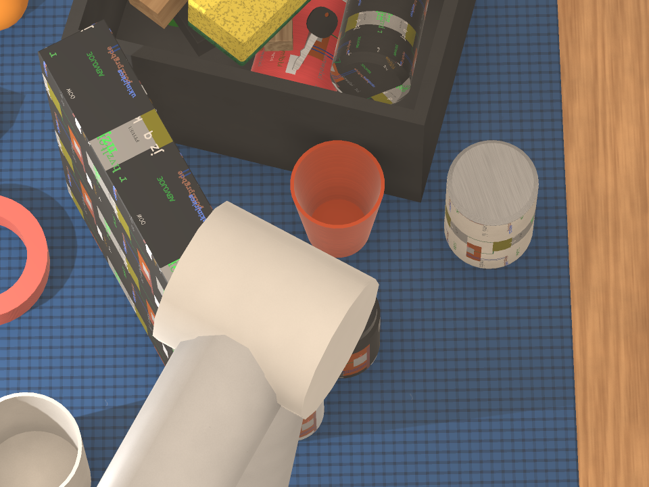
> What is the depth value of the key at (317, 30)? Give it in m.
2.87 meters
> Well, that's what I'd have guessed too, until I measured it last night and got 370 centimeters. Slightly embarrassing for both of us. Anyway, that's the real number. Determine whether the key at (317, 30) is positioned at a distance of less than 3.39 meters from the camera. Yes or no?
no
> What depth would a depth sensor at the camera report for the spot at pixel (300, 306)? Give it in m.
2.85 meters
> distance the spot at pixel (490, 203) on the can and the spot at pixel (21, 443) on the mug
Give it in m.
0.56 meters
